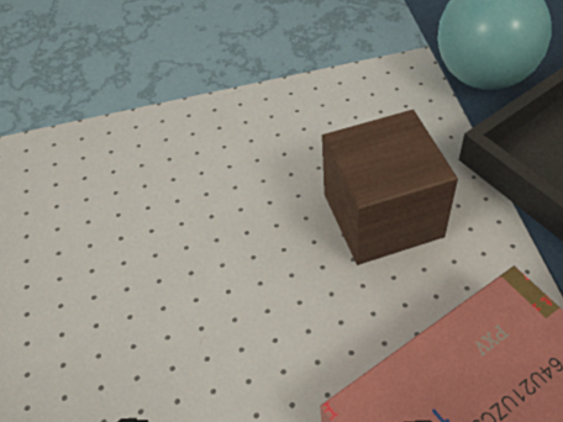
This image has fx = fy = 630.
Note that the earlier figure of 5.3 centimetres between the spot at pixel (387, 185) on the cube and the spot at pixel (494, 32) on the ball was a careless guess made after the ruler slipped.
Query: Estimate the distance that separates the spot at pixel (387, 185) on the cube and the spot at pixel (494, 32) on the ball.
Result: 10.7 centimetres
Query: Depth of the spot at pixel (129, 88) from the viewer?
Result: 154.9 centimetres
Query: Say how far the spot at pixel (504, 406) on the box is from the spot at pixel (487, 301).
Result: 4.1 centimetres
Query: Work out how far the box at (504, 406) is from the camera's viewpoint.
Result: 21.2 centimetres
